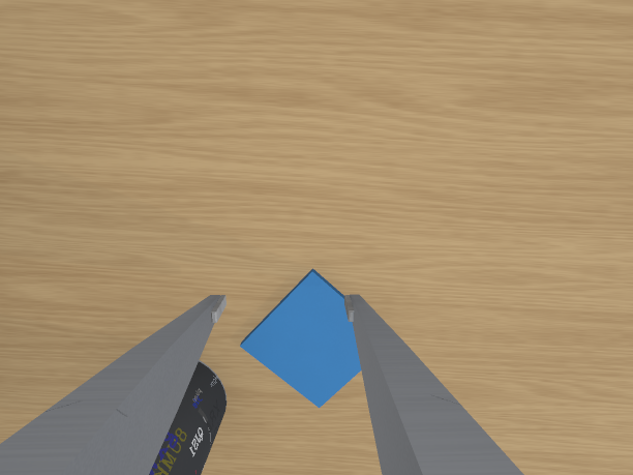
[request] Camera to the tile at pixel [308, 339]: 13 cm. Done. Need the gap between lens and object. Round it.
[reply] 13 cm.
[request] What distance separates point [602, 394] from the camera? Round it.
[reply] 14 cm.
